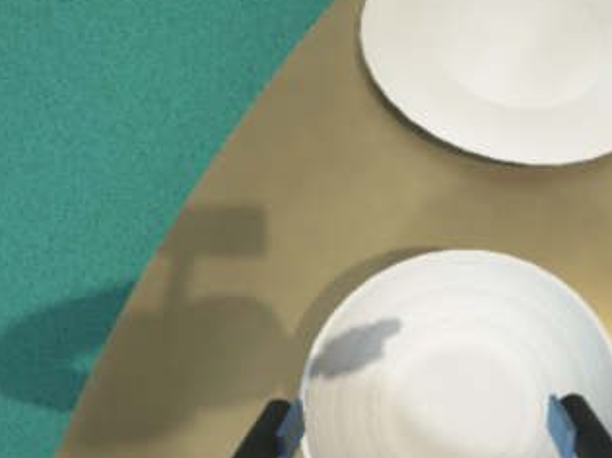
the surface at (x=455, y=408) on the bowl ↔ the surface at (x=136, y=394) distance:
22.2 centimeters.
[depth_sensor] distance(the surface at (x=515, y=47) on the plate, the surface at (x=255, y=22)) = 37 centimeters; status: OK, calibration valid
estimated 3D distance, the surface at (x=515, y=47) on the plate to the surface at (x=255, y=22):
37 centimeters.
